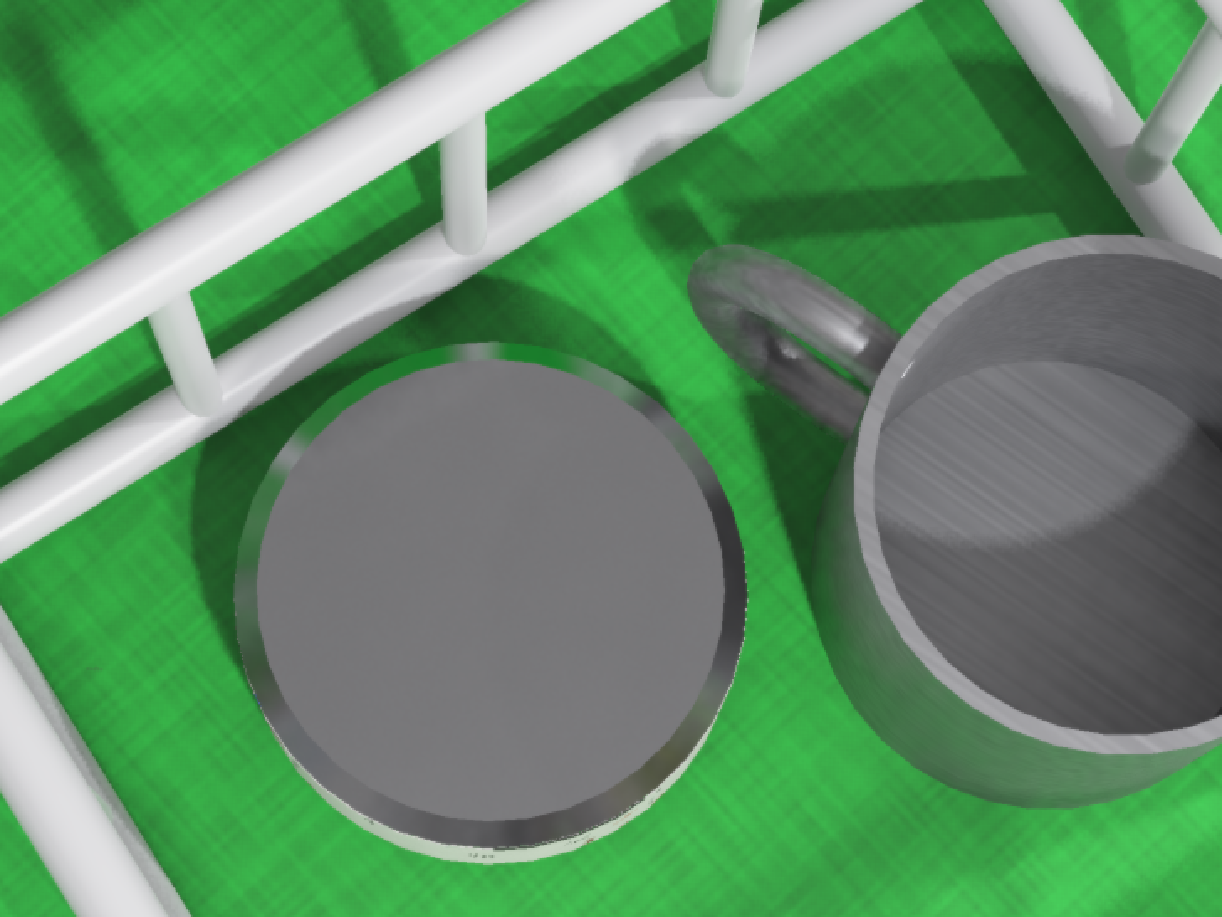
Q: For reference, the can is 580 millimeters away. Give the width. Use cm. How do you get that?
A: Depth: about 58.0 cm (given)
Edge pixels: (308, 782), (672, 419)
Size in pixels = sqrt((672 - 308)^2 + (782 - 419)^2) = 514 px
Focal length: about 3520 px
Real size = depth * size in pixels / focal length = 58.0 * 514 / 3520 = 8.5 cm
